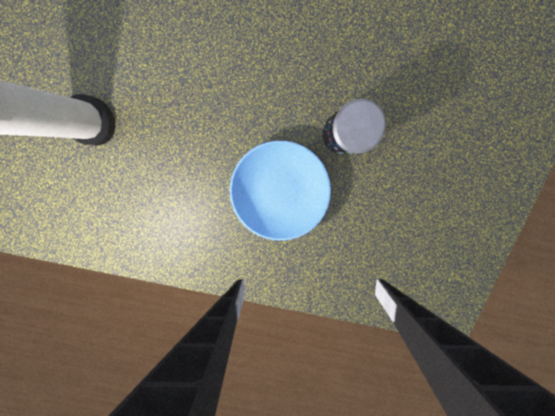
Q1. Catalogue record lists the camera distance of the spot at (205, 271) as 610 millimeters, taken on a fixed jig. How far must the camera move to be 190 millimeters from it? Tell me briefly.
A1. That would be 420 millimeters.

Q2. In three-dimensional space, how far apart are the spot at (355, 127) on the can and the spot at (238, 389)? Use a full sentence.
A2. Between the spot at (355, 127) on the can and the spot at (238, 389), the distance is 2039 millimeters.

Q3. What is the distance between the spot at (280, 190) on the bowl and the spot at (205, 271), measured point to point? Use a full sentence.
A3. The distance from the spot at (280, 190) on the bowl to the spot at (205, 271) is 304 millimeters.

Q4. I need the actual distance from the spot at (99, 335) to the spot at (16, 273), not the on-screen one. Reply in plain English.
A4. Straight-line distance, the spot at (99, 335) to the spot at (16, 273): 688 millimeters.

